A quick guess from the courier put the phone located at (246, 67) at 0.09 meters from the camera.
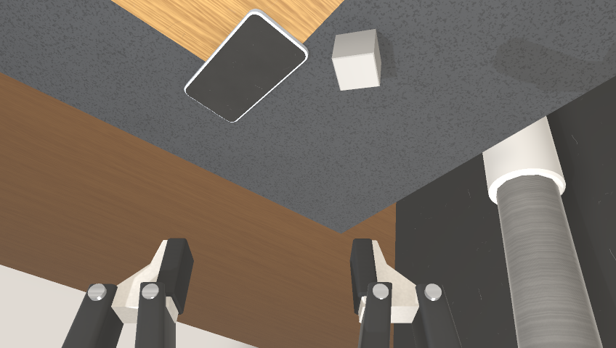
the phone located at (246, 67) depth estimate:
0.46 meters.
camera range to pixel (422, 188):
0.82 meters.
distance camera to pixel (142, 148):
2.12 meters.
